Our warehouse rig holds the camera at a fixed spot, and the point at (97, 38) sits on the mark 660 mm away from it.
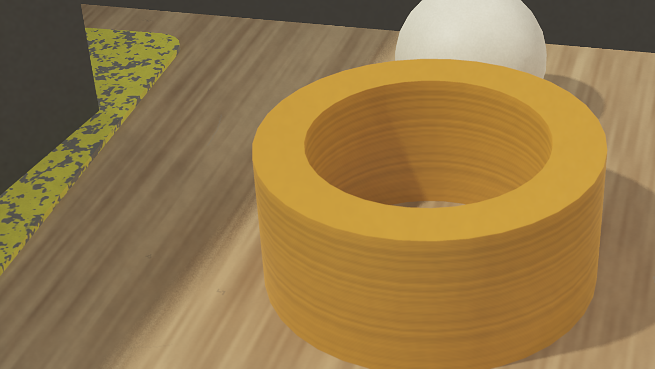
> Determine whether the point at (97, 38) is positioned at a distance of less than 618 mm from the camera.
No
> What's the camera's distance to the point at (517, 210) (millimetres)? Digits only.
406
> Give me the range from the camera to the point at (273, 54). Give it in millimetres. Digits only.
639
